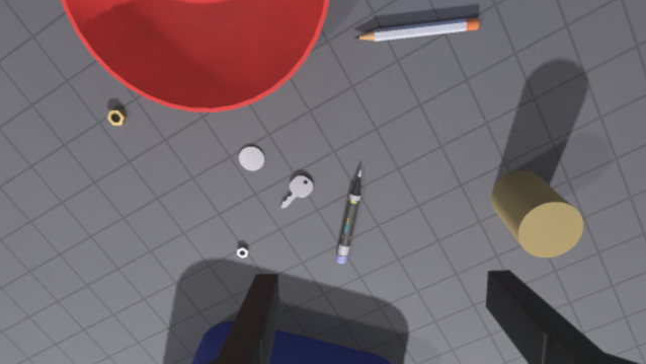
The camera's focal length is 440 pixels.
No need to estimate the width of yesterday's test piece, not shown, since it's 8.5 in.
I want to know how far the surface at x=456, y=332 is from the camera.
About 18.2 in.
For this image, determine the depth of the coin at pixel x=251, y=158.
About 15.7 in.
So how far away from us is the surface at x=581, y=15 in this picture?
About 13.6 in.
